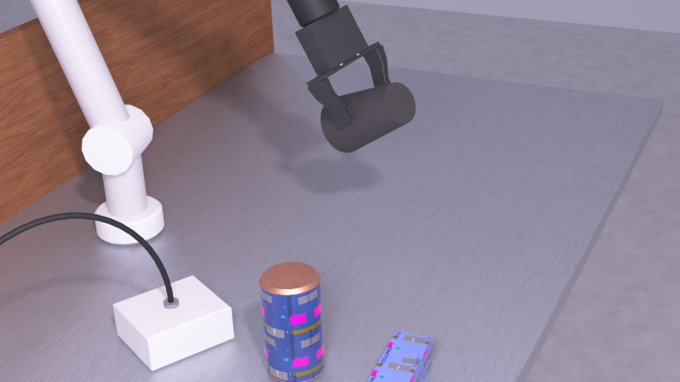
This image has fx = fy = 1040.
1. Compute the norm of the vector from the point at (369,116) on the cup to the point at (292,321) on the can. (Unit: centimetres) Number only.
31.3
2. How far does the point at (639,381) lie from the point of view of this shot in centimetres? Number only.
264
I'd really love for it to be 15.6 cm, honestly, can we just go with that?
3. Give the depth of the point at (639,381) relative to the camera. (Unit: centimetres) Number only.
264
